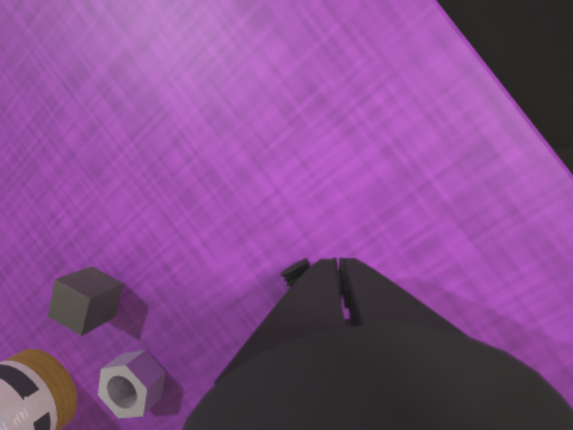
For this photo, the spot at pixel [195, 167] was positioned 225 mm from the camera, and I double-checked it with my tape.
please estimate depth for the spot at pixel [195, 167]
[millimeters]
225 mm.
